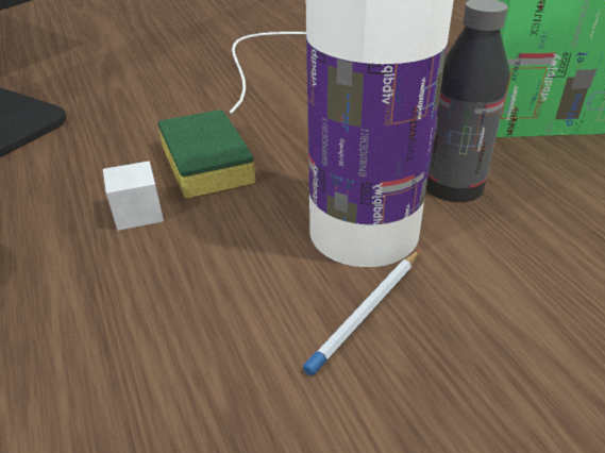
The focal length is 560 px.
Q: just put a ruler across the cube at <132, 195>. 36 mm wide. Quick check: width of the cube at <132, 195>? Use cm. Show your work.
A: True size = 3.6 cm (given)
Answer: 3.6 cm
